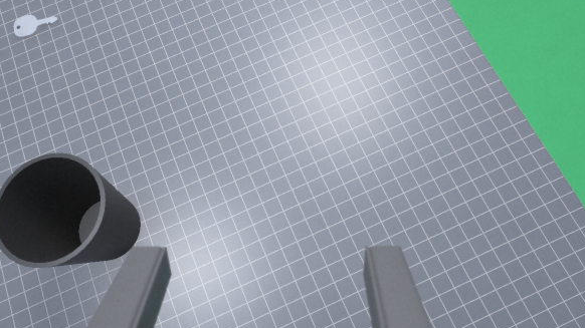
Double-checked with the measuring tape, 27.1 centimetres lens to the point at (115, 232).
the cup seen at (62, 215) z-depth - 30.2 centimetres
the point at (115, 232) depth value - 27.1 centimetres
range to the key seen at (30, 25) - 37 centimetres
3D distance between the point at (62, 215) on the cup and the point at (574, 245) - 33.1 centimetres
